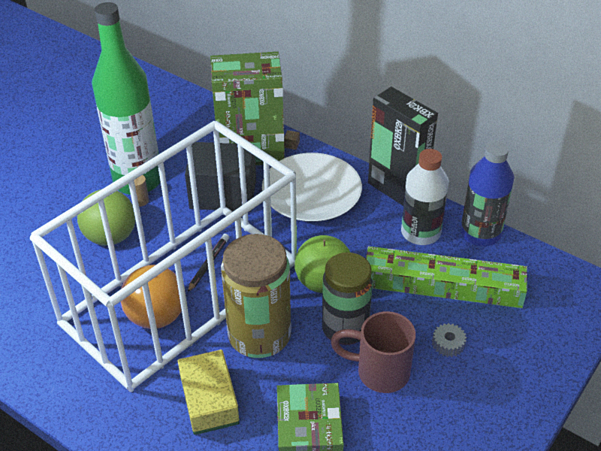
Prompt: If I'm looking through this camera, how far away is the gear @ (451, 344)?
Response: ~1.147 metres

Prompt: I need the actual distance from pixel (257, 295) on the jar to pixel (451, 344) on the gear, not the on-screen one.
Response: ~0.268 metres

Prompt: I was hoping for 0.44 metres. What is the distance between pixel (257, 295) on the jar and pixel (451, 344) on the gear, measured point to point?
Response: ~0.268 metres

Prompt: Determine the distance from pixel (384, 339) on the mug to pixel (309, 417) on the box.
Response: ~0.149 metres

